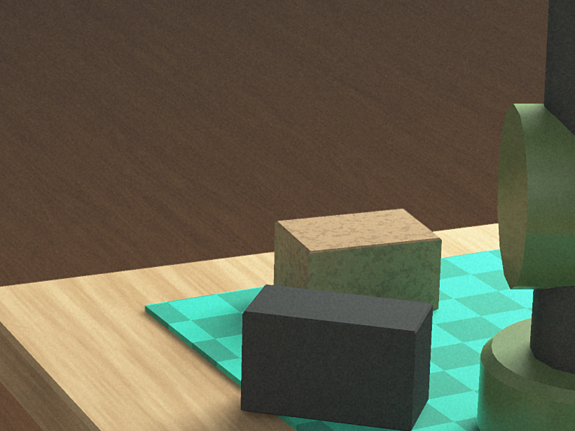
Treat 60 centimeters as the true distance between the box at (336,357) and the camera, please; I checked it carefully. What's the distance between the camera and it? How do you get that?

Distance = 60.0 cm (from the question)
Answer: 60.0 cm
